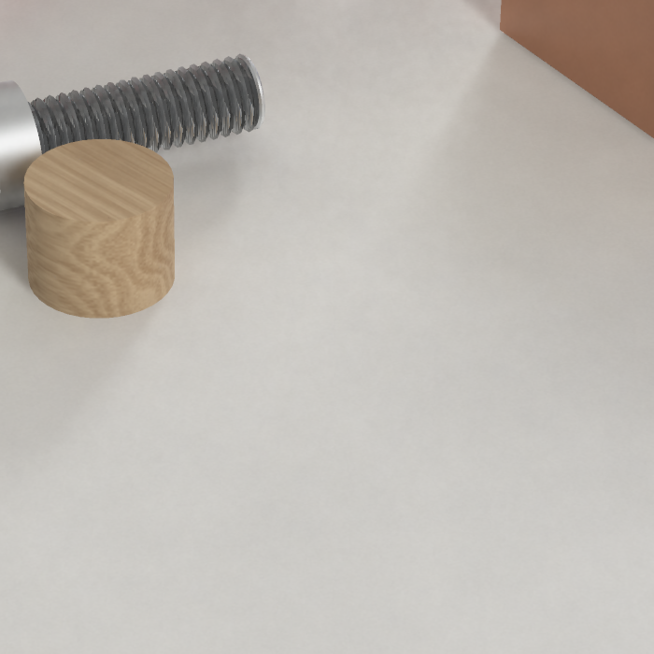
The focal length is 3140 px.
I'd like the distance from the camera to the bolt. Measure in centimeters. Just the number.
77.5
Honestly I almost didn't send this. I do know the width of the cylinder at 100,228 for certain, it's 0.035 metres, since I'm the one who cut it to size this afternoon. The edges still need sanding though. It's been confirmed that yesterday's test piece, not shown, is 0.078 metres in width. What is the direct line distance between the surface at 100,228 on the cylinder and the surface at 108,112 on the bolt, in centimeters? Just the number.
5.7
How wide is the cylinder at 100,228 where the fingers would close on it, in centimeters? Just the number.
3.5
